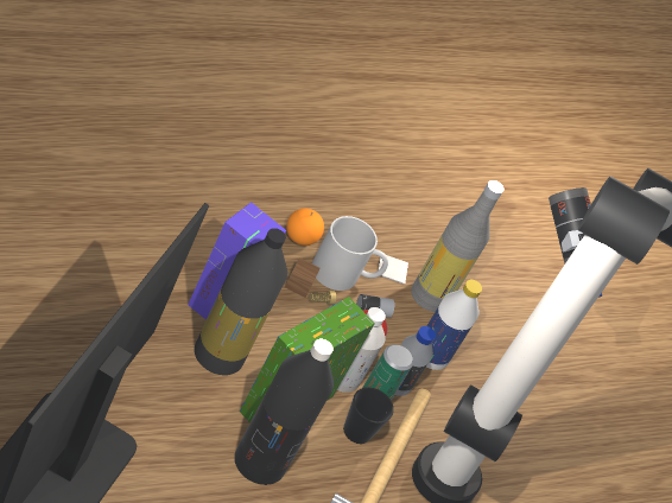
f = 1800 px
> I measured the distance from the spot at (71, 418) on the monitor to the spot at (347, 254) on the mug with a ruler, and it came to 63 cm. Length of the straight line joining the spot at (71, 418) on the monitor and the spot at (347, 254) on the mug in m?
0.63 metres
